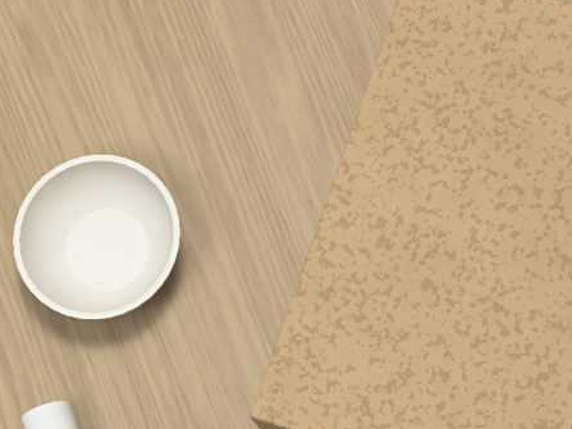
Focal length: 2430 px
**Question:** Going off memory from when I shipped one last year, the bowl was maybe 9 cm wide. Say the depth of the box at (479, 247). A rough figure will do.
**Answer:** 108 cm.

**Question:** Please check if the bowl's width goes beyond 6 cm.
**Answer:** Yes.

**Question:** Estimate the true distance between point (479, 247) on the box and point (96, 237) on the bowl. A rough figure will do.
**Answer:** 22 cm.

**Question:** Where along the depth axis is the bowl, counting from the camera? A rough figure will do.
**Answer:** 121 cm.

